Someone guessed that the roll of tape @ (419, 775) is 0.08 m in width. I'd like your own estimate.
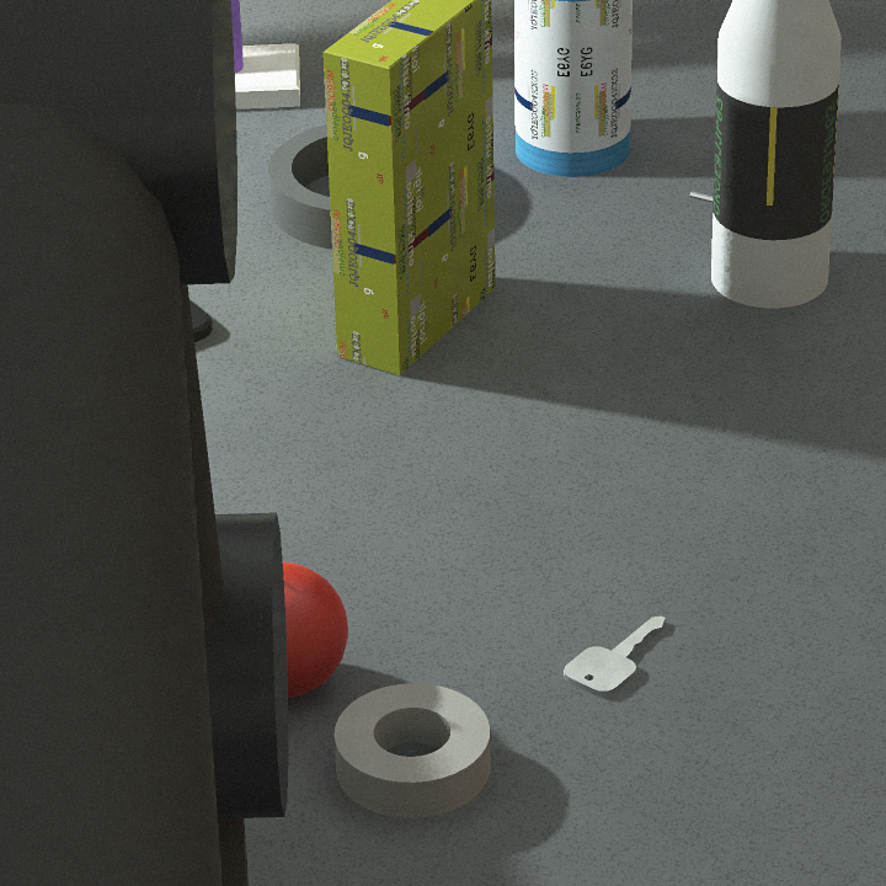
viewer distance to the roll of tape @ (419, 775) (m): 1.3
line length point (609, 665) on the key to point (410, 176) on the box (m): 0.28
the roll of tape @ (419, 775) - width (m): 0.06
